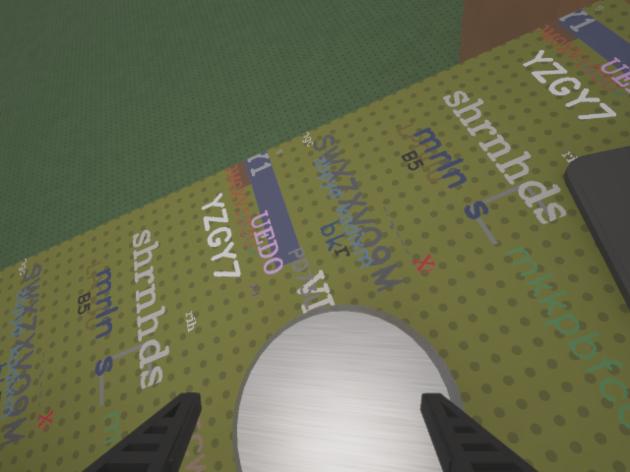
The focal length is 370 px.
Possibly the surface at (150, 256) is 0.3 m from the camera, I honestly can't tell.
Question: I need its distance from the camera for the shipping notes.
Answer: Maybe 0.232 m.

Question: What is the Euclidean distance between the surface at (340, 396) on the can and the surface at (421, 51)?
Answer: Somewhere around 1.753 m.

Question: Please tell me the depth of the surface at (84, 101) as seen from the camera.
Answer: It's 2.137 m away.

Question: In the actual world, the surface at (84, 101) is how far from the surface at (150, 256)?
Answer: Close to 2.398 m.

